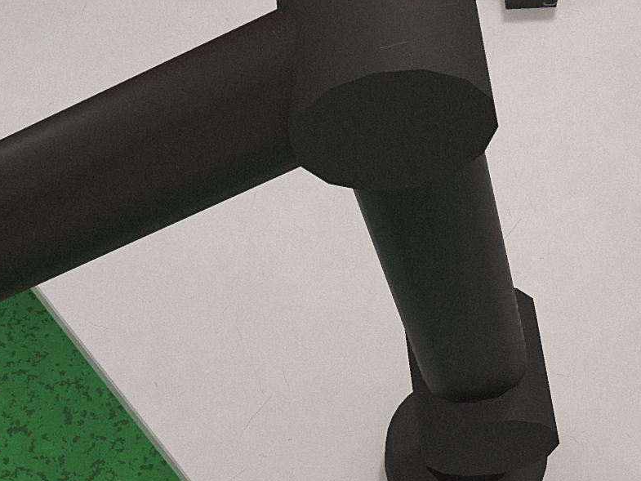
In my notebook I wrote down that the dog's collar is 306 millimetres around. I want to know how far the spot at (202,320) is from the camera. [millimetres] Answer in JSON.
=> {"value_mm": 1208}
